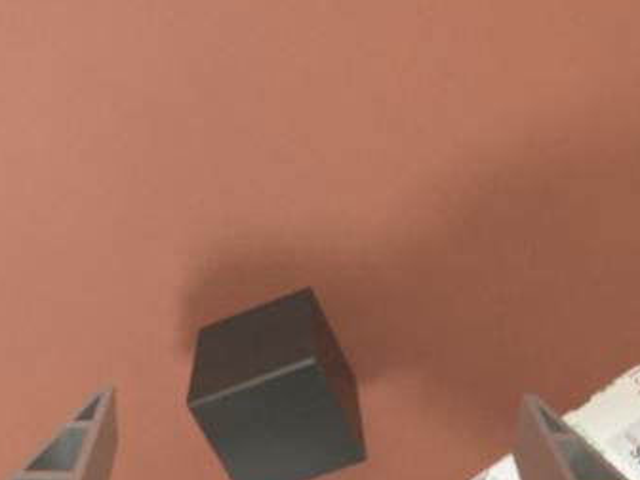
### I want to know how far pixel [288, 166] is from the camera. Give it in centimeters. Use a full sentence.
The distance between the lens and pixel [288, 166] is 14.6 cm.

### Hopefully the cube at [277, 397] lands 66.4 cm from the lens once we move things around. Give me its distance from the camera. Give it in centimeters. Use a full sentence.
The z-distance from the camera to the cube at [277, 397] is 13.9 cm.

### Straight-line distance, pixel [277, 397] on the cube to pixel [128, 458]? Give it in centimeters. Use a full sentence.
A straight line from pixel [277, 397] on the cube to pixel [128, 458] would be 5.5 cm long.

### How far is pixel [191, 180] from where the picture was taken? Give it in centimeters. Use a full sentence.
Measured from the camera, pixel [191, 180] is 14.7 cm away.

